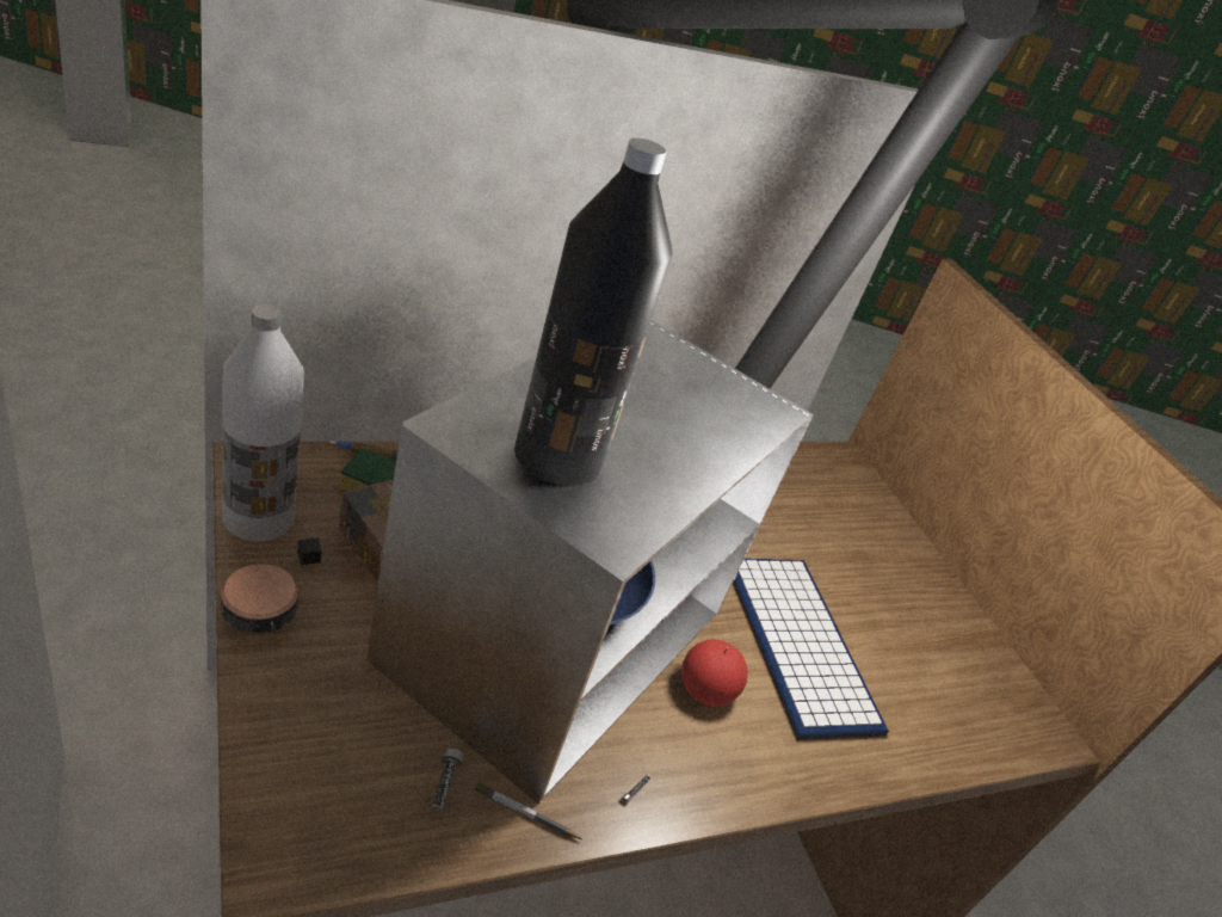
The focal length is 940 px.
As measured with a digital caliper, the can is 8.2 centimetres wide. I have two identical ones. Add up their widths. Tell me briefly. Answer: It works out to 16.4 centimetres.
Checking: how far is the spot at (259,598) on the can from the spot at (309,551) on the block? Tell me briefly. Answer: It comes to 10.7 centimetres.
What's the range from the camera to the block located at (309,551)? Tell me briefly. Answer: 116.3 centimetres.
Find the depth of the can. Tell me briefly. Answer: Depth: 107 centimetres.
